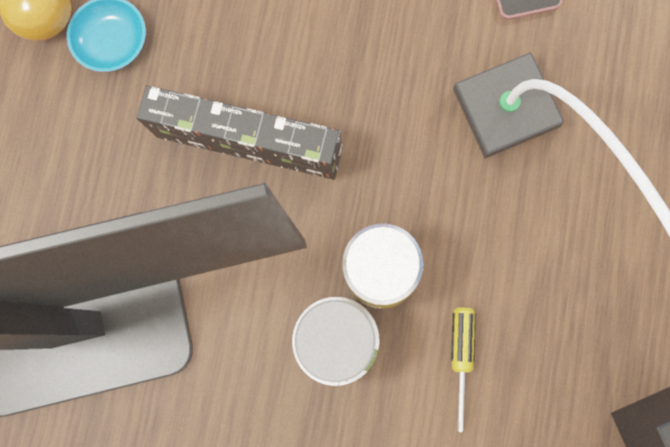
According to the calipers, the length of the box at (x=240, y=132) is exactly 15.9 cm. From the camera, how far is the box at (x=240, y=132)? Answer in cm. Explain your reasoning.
Physical size: about 15.9 cm (from the question)
Edge pixels: (139, 108), (341, 156)
Size in the image = sqrt((341 - 139)^2 + (156 - 108)^2) = 208 px
Focal length: about 900 px
Distance = focal length * physical size / size in the image = 900 * 15.9 / 208 = 68.8 cm
